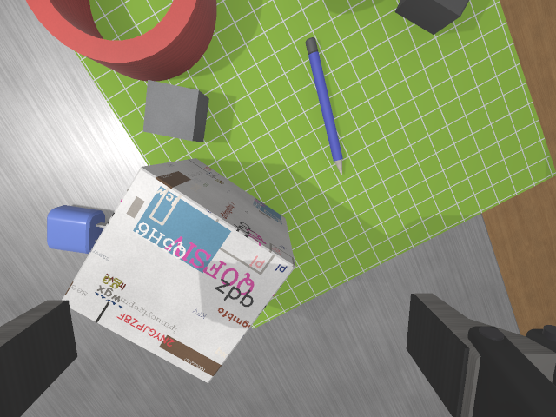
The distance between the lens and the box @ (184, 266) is 13.7 cm.
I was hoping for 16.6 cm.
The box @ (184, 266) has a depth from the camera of 13.7 cm.
